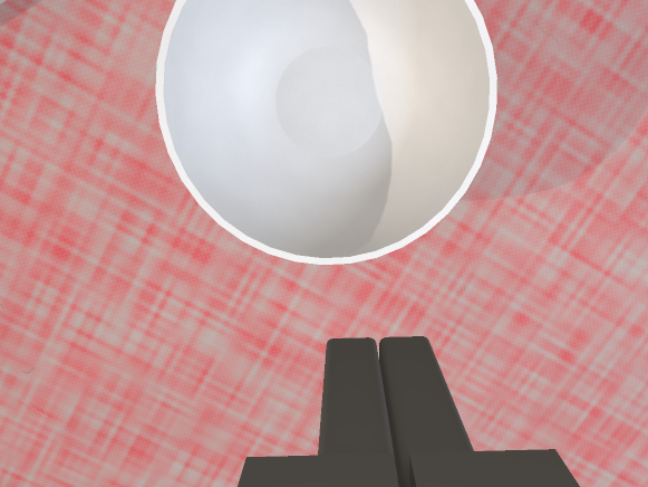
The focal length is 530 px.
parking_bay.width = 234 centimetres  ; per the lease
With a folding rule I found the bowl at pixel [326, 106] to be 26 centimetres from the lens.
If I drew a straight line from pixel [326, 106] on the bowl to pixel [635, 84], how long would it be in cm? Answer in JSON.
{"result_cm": 16}
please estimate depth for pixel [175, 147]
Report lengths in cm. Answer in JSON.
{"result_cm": 22}
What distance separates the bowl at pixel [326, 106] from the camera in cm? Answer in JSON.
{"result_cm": 26}
